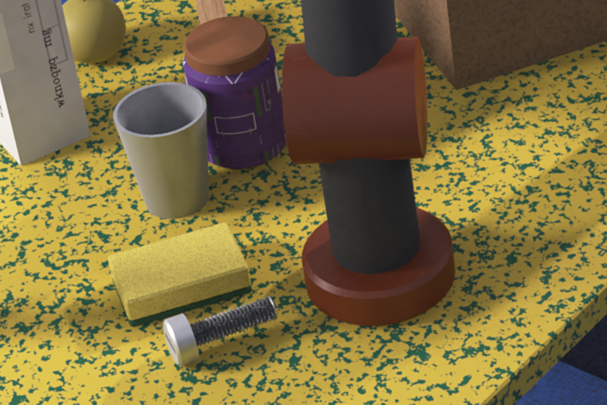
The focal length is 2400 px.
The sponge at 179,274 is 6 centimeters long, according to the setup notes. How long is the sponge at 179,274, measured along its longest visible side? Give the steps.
Actual size = 6.0 cm (from the question)
No estimate is needed, so the answer is 6.0 cm.
